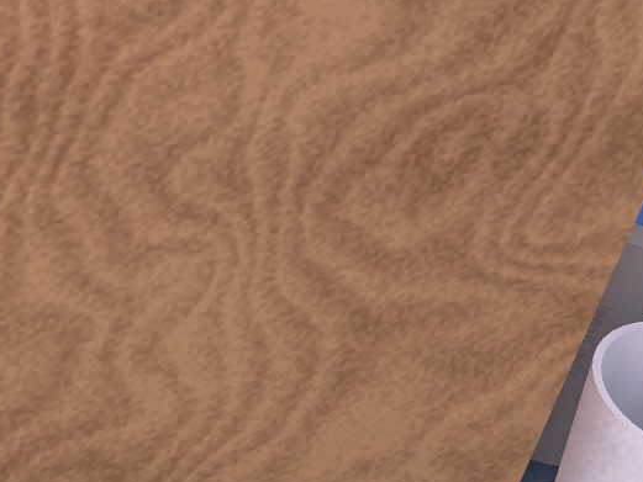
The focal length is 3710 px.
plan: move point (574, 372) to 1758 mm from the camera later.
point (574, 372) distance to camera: 1332 mm.
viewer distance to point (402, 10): 1081 mm.
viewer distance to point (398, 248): 1160 mm.
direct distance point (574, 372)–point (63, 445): 250 mm.
